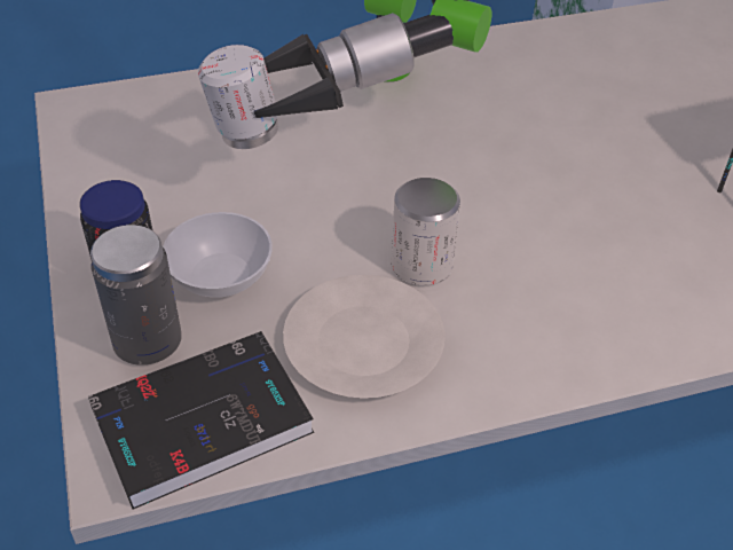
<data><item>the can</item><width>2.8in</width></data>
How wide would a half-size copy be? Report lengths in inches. 1.4in
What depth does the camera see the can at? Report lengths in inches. about 41.4in
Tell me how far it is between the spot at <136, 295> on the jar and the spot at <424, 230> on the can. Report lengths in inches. about 12.5in
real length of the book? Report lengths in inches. about 7.6in
